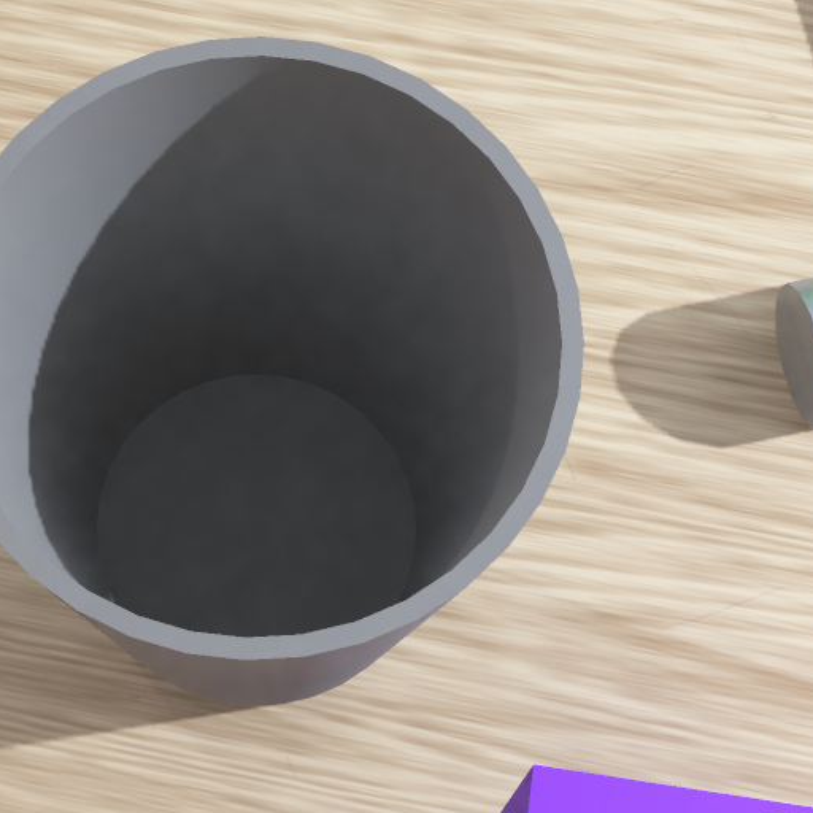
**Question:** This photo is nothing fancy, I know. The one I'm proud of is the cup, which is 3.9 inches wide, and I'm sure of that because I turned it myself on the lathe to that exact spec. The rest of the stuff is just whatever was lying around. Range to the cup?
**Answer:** 19.2 inches

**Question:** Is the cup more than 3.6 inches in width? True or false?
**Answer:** true

